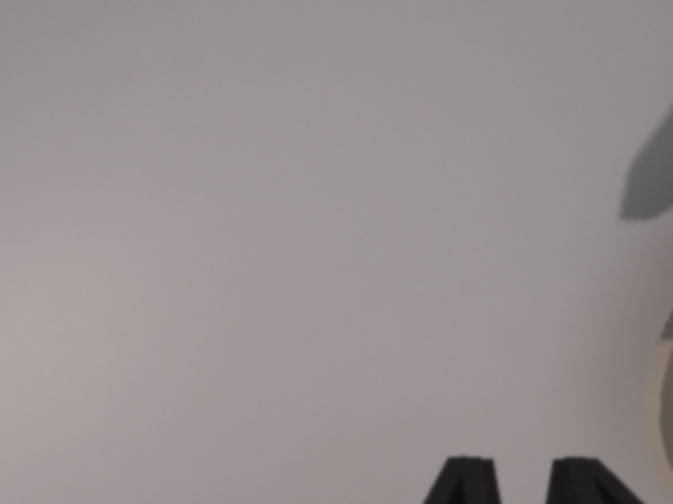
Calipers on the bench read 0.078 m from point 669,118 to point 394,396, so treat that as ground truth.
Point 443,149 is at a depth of 0.108 m.
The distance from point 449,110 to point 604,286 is 0.048 m.
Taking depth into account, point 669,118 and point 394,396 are 0.078 m apart.
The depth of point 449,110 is 0.105 m.
